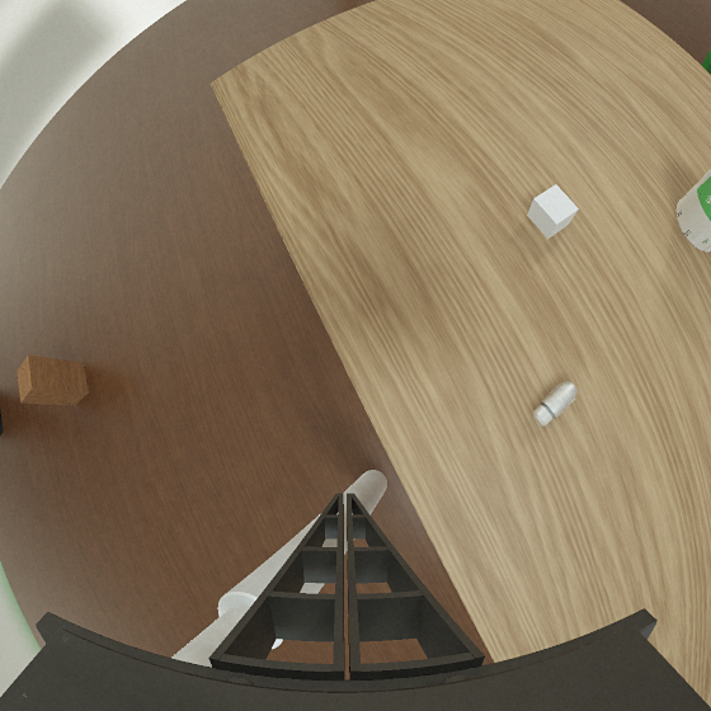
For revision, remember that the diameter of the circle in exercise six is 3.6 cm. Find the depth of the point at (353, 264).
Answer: Looks like 35.6 cm.
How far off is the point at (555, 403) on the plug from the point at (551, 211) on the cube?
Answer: ~18.1 cm
